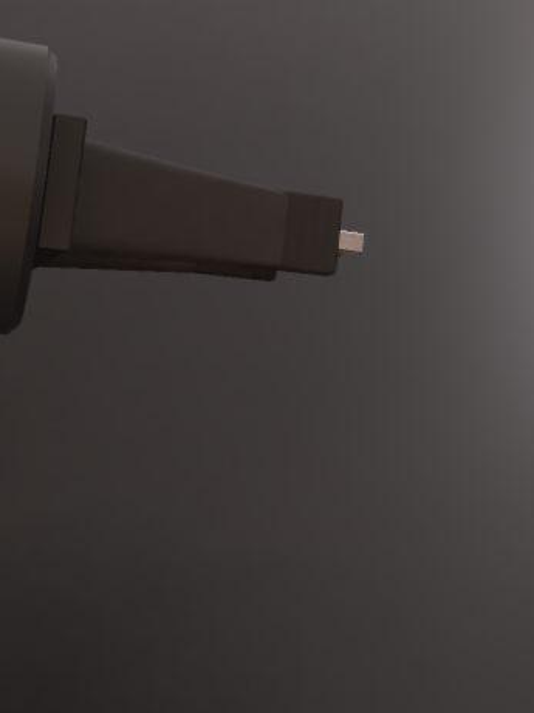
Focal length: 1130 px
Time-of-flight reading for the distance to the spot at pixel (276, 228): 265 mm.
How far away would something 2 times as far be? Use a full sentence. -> It works out to 530 mm.
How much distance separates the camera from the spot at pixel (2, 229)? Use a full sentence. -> The camera sees the spot at pixel (2, 229) at a depth of 210 mm.
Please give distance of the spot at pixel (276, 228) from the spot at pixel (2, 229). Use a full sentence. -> The 3D distance between the spot at pixel (276, 228) and the spot at pixel (2, 229) comes to 75 mm.
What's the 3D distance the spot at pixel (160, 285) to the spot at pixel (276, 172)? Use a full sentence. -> Taking depth into account, the spot at pixel (160, 285) and the spot at pixel (276, 172) are 105 mm apart.
